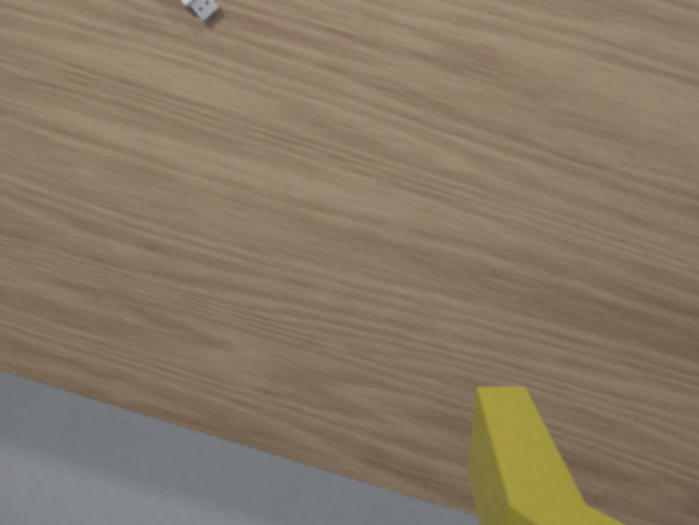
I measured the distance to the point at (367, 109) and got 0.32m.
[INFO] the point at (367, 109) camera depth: 0.32m
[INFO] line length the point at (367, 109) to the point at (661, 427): 0.229m
